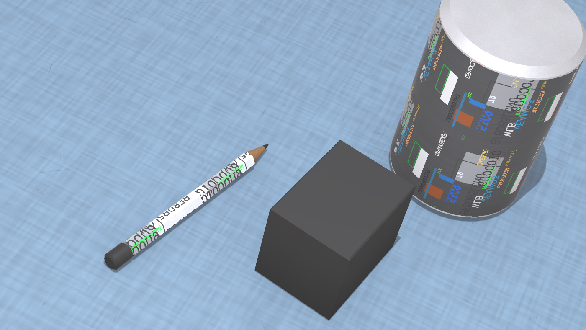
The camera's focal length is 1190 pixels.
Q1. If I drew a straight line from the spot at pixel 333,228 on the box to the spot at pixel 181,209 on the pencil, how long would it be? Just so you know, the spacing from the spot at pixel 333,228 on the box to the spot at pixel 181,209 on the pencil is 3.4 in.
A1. Straight line: 3.4 in.

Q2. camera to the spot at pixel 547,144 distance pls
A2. The depth is 27 in.

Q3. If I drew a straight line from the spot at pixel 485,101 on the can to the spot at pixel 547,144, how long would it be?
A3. I get 5.1 in.

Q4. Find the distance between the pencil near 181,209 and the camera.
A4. That's 23.4 in.

